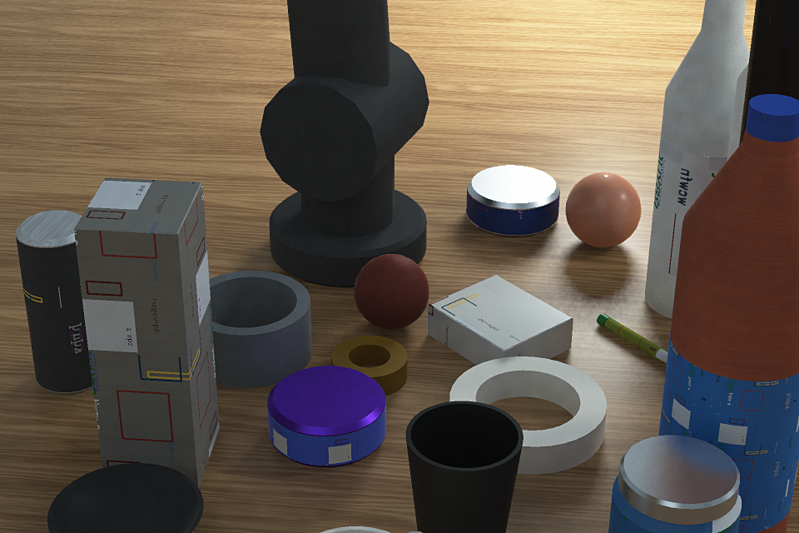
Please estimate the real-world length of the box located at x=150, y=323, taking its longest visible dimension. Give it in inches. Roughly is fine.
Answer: Looks like 8 inches.
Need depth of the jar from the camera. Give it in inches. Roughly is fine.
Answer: Close to 33 inches.
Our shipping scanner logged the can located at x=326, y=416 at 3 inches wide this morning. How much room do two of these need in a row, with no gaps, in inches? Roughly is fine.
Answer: It works out to 6 inches.
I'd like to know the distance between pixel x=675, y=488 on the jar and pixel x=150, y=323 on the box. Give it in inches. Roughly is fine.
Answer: 13 inches
